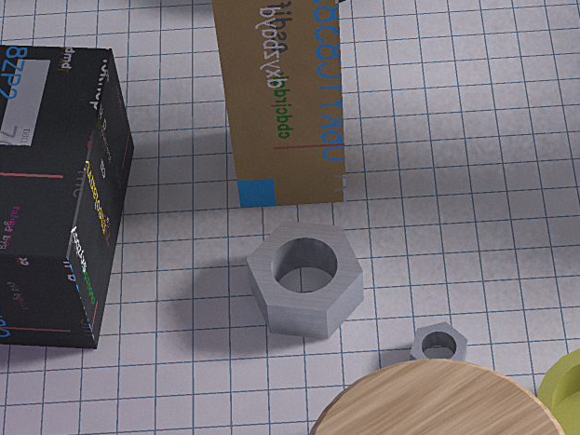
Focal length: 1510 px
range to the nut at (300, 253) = 58.1 centimeters.
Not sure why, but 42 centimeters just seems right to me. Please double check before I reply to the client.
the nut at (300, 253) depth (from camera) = 58.1 centimeters.
